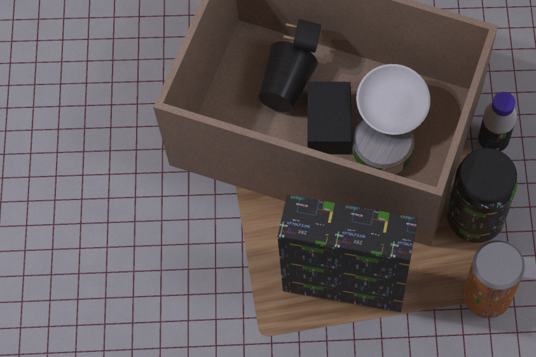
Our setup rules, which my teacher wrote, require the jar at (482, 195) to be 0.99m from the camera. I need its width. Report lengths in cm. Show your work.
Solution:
Distance from the camera ~ 153.9 cm
Edges: (452, 188), (511, 202)
Apparent size = sqrt((511 - 452)**2 + (202 - 188)**2) = 61 px
Focal length ~ 1200 px
True size = distance from the camera * apparent size / focal length = 153.9 * 61 / 1200 = 7.8 cm
